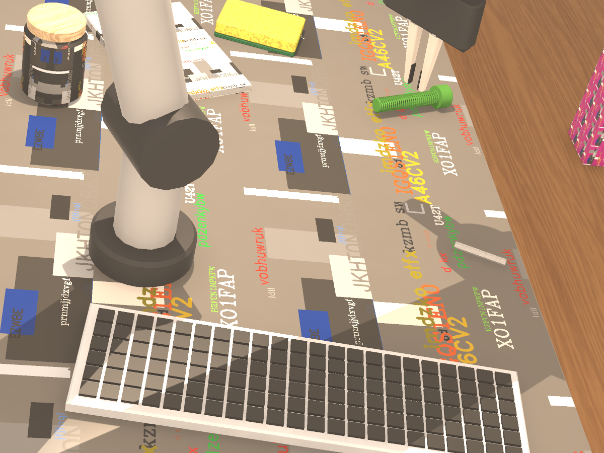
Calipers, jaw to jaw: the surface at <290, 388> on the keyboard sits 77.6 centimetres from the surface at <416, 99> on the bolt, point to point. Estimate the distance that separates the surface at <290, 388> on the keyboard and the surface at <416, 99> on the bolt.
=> 77.6 centimetres
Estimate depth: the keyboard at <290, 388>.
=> That's 150.3 centimetres.
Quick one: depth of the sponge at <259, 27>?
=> That's 217.5 centimetres.
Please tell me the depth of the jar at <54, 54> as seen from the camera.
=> 183.8 centimetres from the camera.
